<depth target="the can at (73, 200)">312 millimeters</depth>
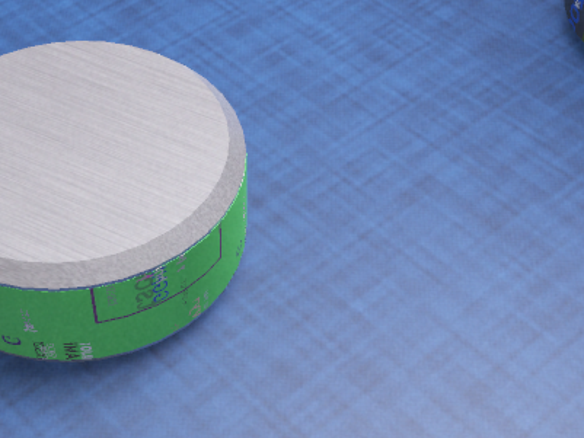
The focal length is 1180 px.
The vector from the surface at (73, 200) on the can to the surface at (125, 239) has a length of 21 millimeters.
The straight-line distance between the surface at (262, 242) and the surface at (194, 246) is 52 millimeters.
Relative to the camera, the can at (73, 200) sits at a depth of 312 millimeters.
